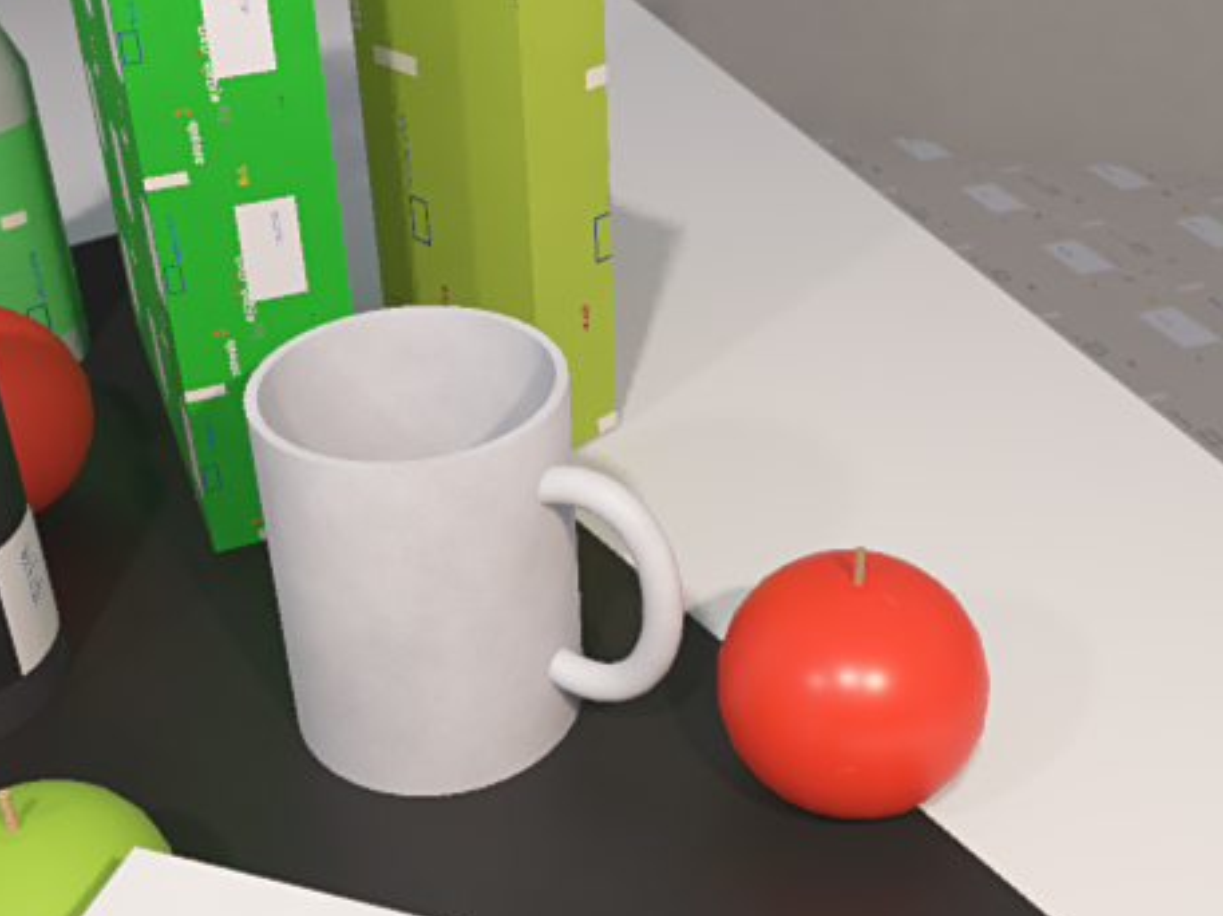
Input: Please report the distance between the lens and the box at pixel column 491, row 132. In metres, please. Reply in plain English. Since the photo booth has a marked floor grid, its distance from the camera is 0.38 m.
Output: The depth is 0.38 m.
